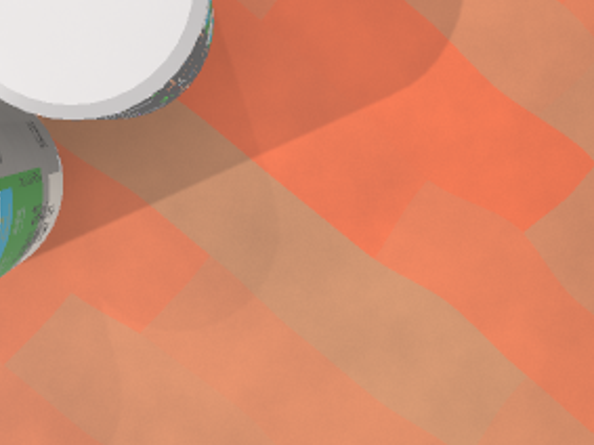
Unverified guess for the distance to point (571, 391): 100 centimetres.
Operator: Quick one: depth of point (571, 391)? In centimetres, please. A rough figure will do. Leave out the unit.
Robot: 38
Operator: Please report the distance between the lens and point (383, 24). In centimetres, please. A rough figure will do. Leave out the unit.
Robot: 36
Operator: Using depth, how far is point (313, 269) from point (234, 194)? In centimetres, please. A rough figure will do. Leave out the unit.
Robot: 4
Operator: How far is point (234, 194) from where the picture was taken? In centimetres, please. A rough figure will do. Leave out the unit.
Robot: 36
